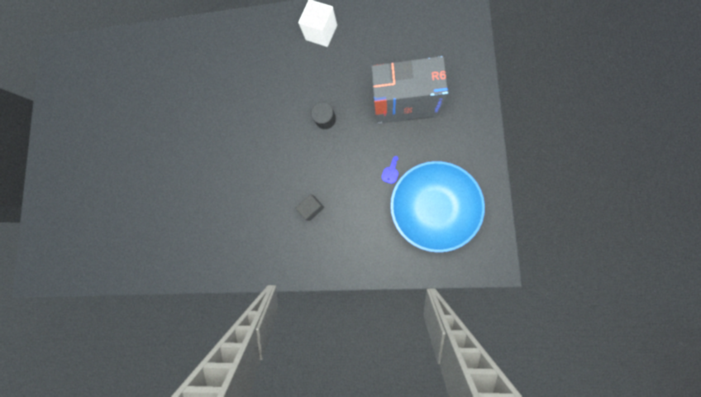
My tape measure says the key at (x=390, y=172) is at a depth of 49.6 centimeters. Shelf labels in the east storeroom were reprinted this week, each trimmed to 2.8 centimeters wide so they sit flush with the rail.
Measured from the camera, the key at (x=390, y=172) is 49.6 centimeters away.
